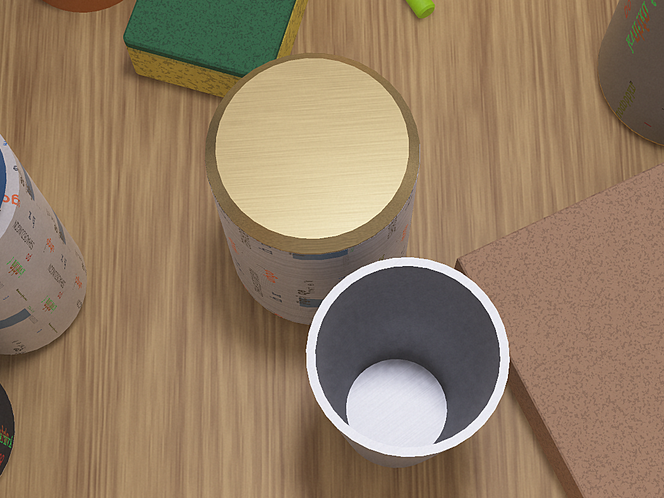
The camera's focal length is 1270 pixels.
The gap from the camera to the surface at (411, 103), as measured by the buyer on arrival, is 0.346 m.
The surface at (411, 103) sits 0.346 m from the camera.
